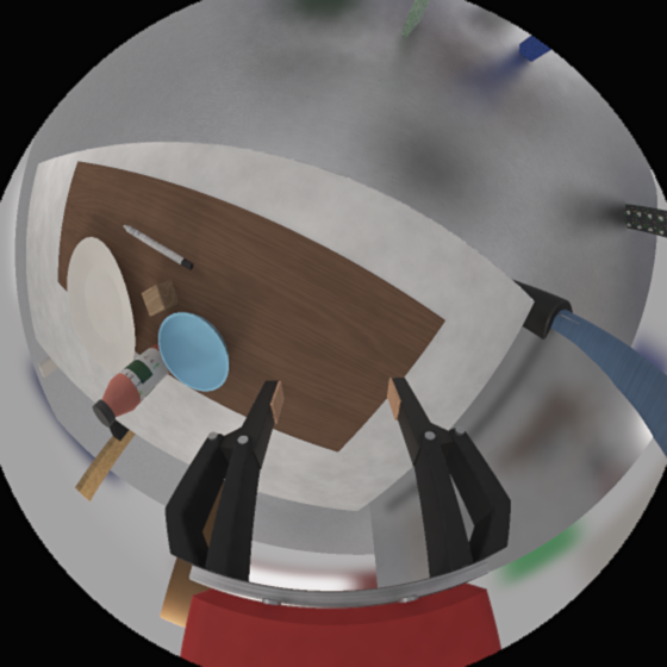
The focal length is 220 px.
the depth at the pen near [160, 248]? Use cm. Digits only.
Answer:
19.4
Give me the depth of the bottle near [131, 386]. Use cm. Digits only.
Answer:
17.7
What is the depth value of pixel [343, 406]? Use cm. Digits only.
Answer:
28.9
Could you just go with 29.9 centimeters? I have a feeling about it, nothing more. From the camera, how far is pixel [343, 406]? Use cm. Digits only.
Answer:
28.9
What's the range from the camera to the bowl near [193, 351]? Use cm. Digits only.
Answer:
25.3
